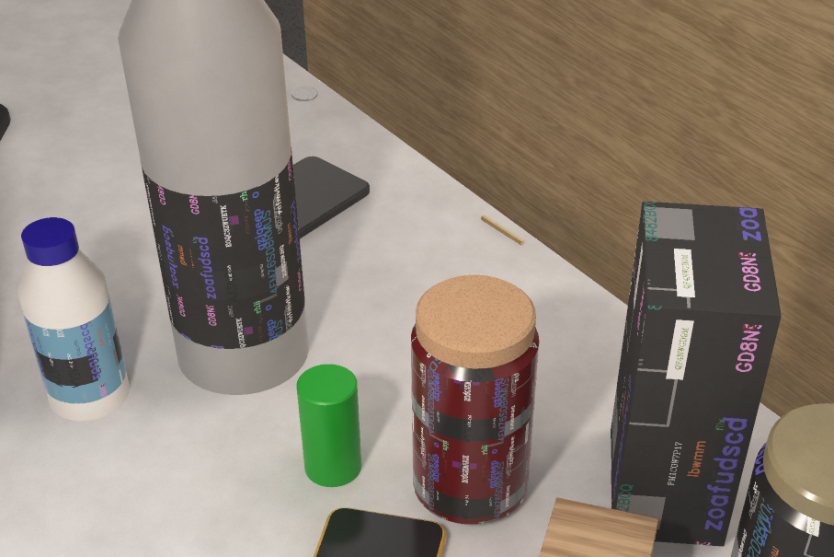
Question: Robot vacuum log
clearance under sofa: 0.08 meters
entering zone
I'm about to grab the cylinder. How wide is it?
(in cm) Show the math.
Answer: Distance ≈ 72.7 cm
Opposite edges: (301, 427), (359, 423)
Apparent span = √((359 − 301)² + (427 − 423)²) = 58 px
Focal length ≈ 1250 px
True span = distance × apparent span / focal length = 72.7 × 58 / 1250 = 3.4 cm
